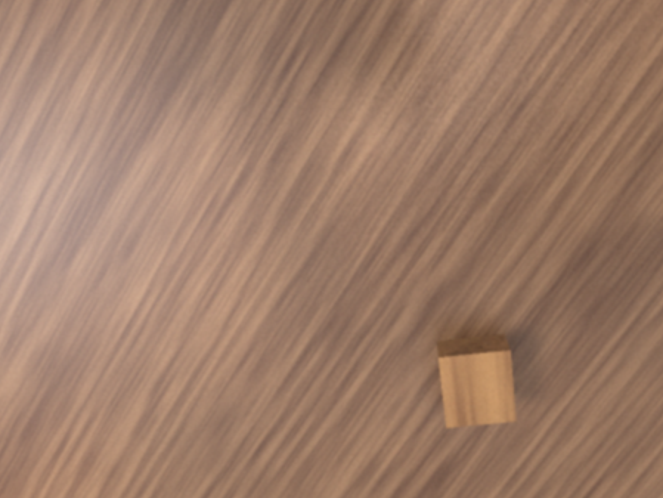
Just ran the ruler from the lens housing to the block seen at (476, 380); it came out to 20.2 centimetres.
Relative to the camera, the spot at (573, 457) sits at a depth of 21.8 centimetres.
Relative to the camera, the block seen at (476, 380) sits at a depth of 20.2 centimetres.
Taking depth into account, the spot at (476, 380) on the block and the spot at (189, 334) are 8.2 centimetres apart.
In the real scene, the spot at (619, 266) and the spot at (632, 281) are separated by 0.6 centimetres, point to point.
